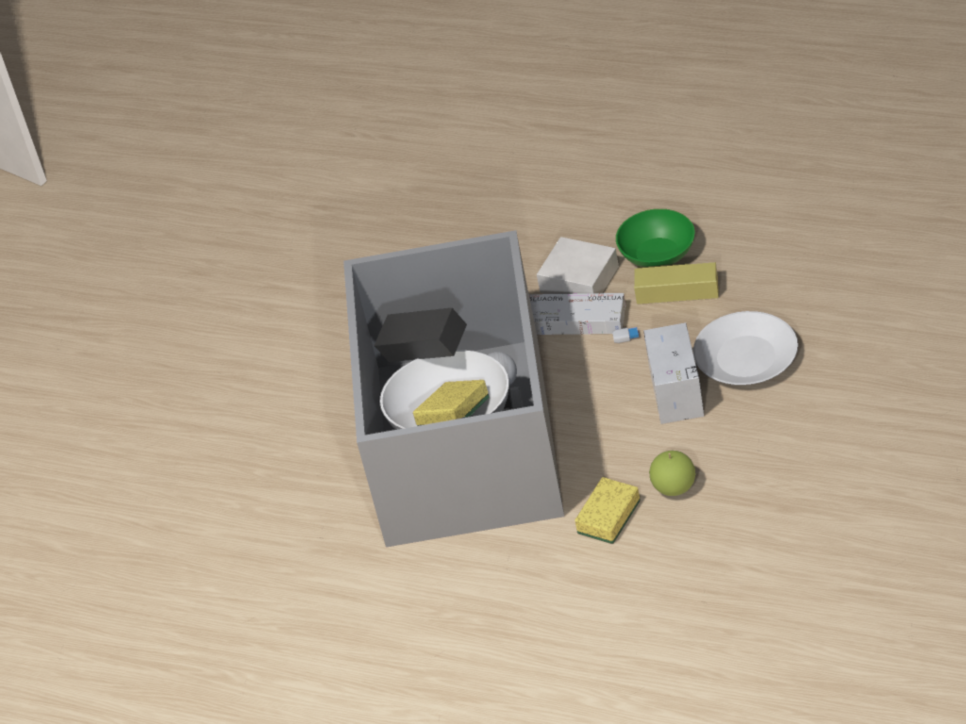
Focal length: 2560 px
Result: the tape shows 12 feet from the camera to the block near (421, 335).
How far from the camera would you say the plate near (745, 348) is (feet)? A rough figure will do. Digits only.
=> 13
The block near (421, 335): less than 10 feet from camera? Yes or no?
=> no
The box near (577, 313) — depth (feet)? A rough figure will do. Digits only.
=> 13
